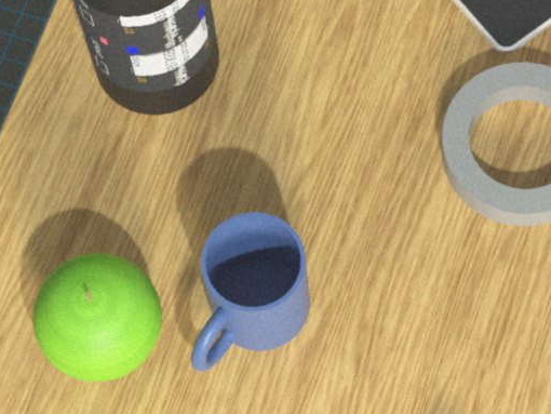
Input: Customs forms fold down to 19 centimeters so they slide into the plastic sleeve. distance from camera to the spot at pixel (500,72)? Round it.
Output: about 136 centimeters
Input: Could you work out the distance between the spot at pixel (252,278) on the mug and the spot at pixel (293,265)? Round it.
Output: about 3 centimeters
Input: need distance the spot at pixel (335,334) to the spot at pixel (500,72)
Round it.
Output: about 21 centimeters
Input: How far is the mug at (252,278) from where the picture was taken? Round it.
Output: about 134 centimeters
